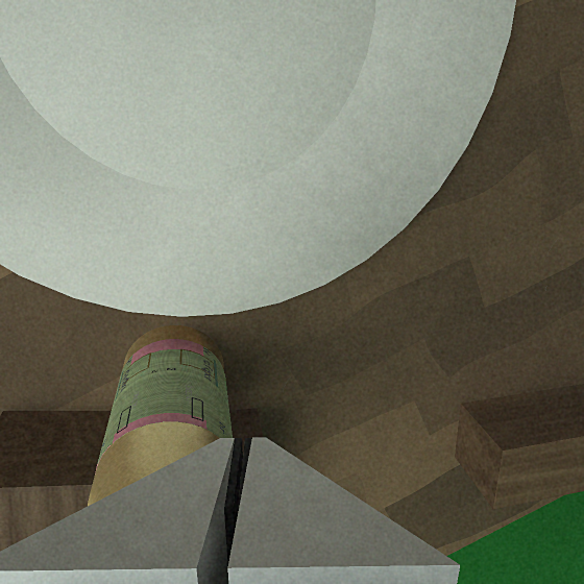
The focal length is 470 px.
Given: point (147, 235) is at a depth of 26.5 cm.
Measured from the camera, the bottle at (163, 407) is 22.1 cm away.
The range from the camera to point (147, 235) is 26.5 cm.
